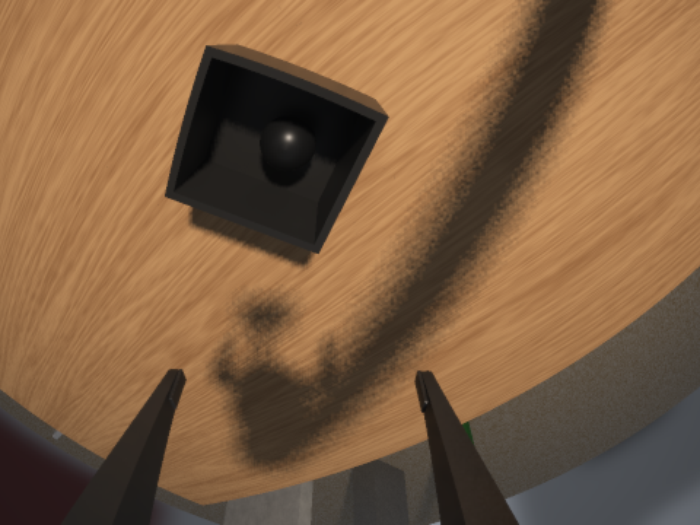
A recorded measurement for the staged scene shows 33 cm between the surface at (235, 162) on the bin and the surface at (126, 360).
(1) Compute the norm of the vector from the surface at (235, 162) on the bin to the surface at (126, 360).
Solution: 33 cm
